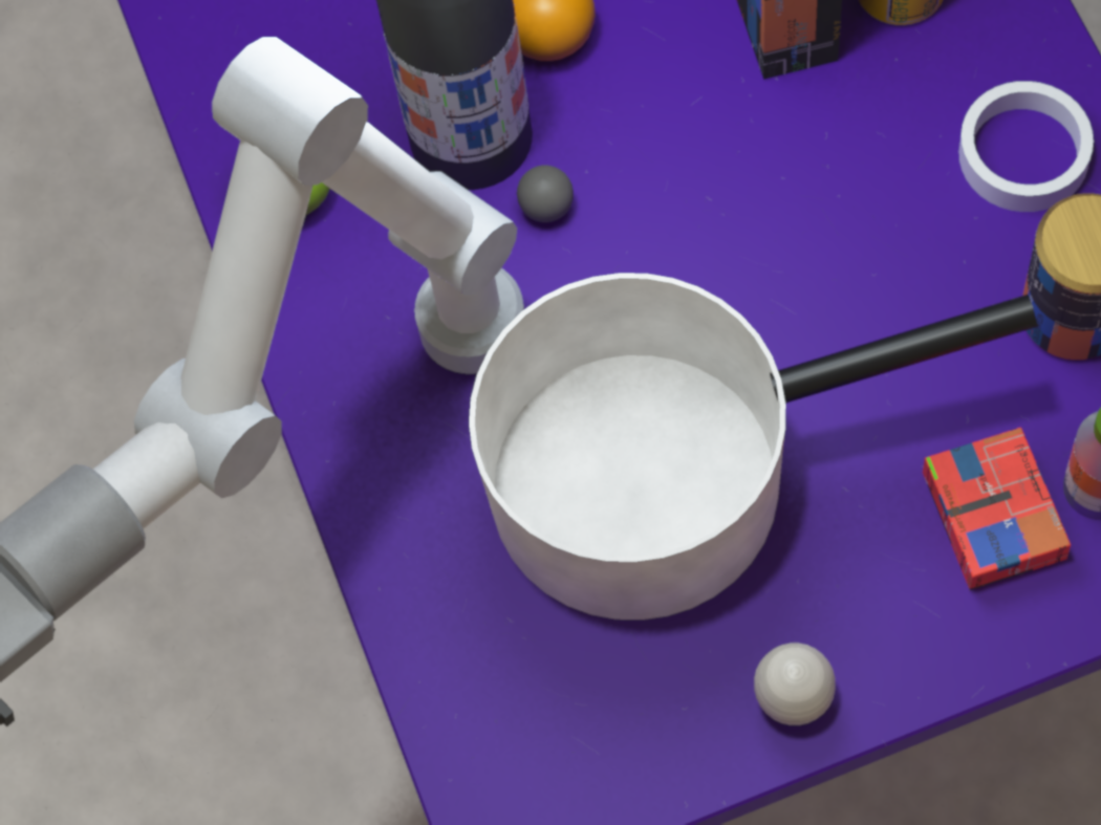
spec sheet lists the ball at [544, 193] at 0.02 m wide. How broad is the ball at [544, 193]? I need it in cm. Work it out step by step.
Physical size ≈ 2.0 cm (as stated)
There's nothing to calculate: the width is 2.0 cm.
